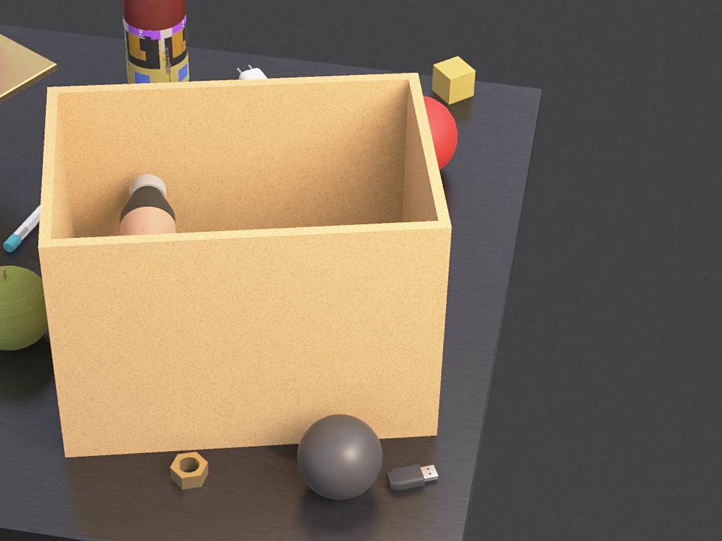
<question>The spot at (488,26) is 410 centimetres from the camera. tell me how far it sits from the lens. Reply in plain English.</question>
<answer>The distance from the camera to the spot at (488,26) is 410 centimetres.</answer>
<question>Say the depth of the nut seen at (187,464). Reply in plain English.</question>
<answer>The depth of the nut seen at (187,464) is 170 centimetres.</answer>
